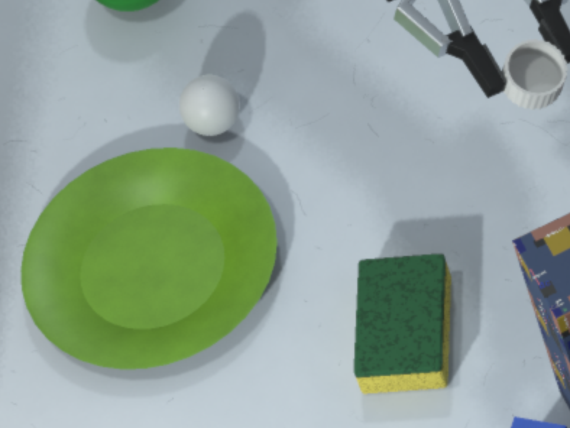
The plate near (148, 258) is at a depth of 3.01 meters.
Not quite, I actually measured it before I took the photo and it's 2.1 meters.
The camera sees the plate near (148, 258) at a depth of 2.1 meters.
